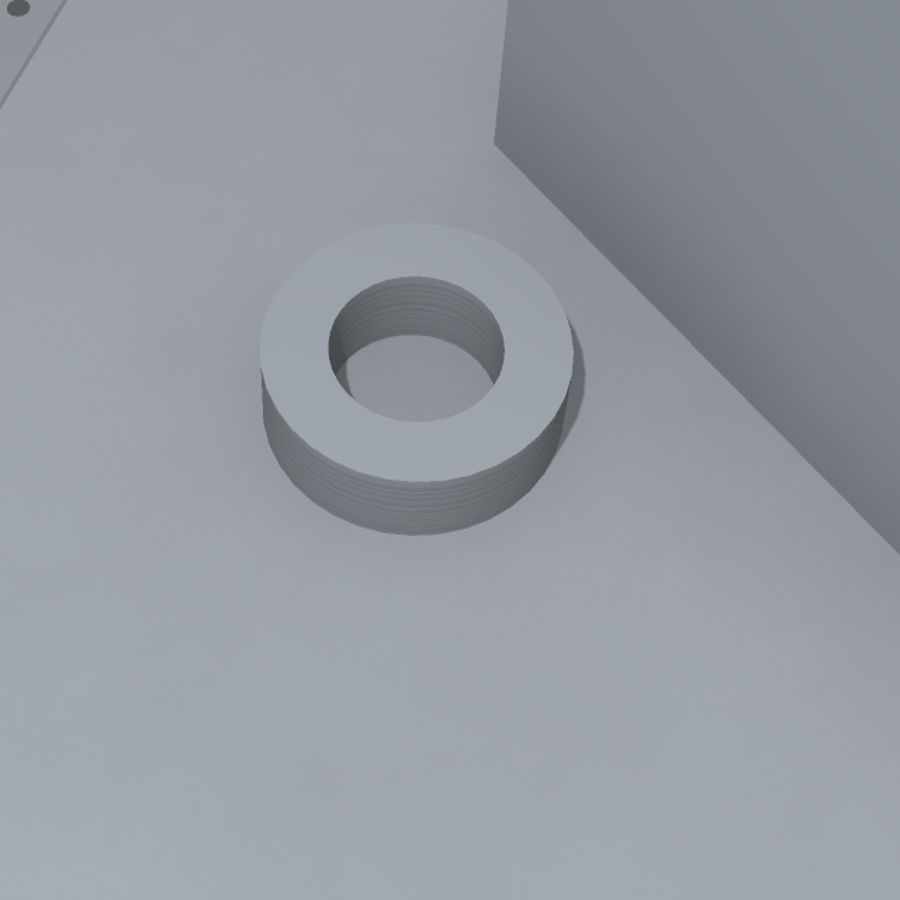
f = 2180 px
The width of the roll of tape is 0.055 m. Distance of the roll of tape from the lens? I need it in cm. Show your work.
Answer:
Physical size = 5.5 cm (from the question)
Edge pixels: (262, 379), (570, 379)
Size in the image = 570 - 262 = 308 px
Depth = focal length * physical size / size in the image = 2180 * 5.5 / 308 = 38.9 cm
